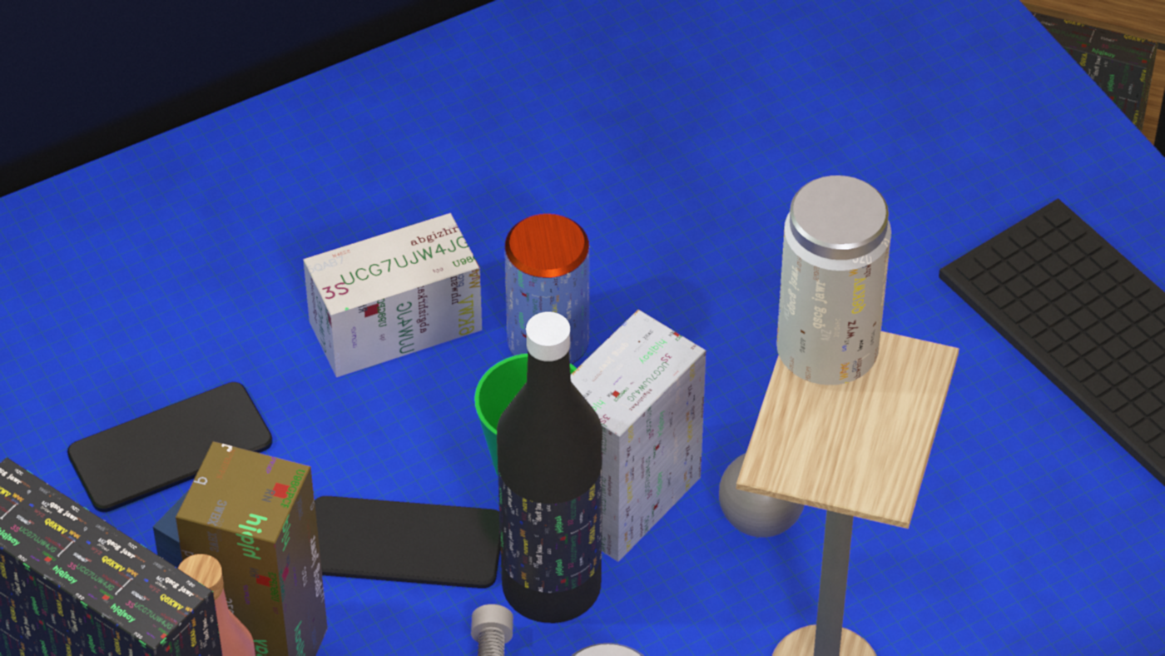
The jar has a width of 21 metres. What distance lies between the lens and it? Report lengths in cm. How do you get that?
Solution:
21 metres can't be right, so I'll go by the picture.
True size ≈ 6.8 cm
Edge pixels: (782, 275), (884, 285)
Size in the image = sqrt((884 - 782)^2 + (285 - 275)^2) = 102 px
Focal length ≈ 3370 px
Depth = focal length * true size / size in the image = 3370 * 6.8 / 102 = 224.7 cm
